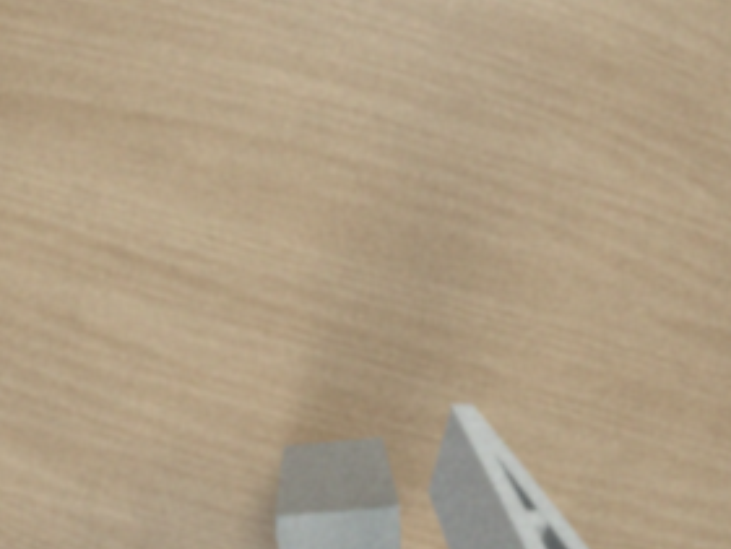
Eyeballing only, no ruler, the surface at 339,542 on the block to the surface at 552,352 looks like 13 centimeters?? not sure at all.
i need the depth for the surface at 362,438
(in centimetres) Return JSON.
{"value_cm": 20}
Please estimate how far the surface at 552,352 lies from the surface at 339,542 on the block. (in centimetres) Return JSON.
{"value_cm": 8.6}
